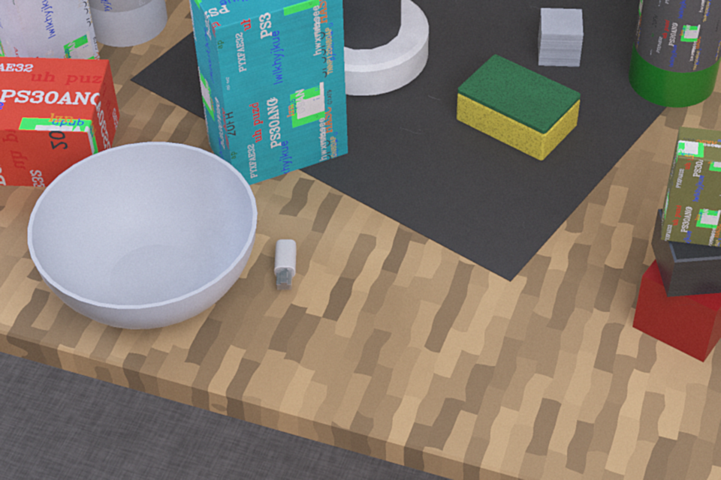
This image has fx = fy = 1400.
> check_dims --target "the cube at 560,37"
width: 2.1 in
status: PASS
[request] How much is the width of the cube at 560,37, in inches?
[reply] 2.1
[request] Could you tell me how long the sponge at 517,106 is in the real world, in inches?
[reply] 5.4
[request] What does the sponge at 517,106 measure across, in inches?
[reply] 3.6
